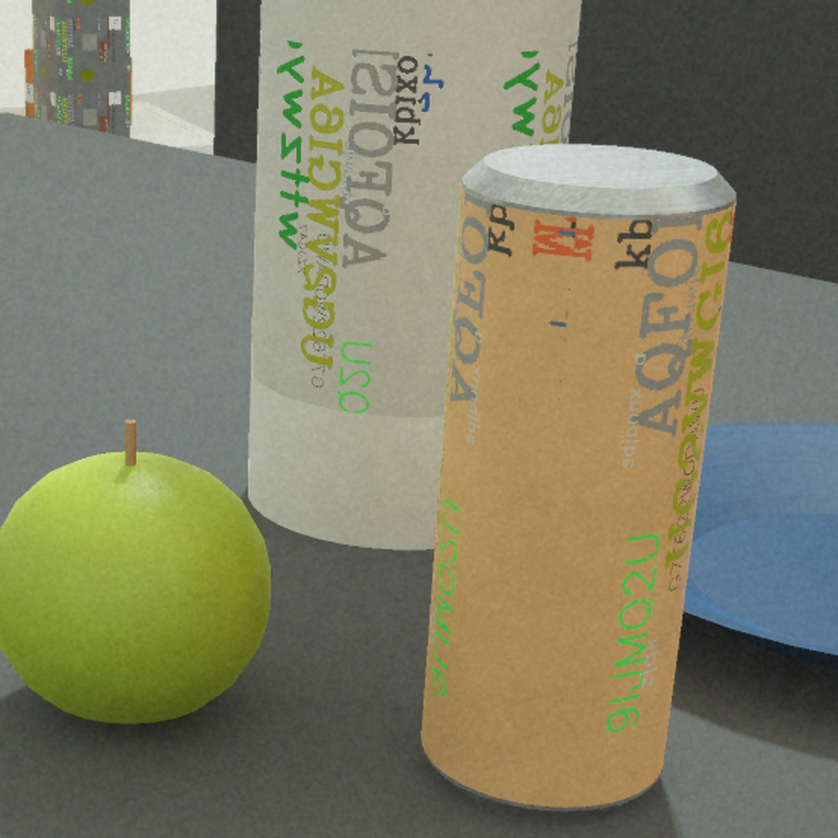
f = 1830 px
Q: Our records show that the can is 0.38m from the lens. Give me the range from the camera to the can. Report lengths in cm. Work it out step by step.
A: Distance from the camera: about 38.0 cm (given)
There's nothing to calculate: the depth is 38.0 cm.
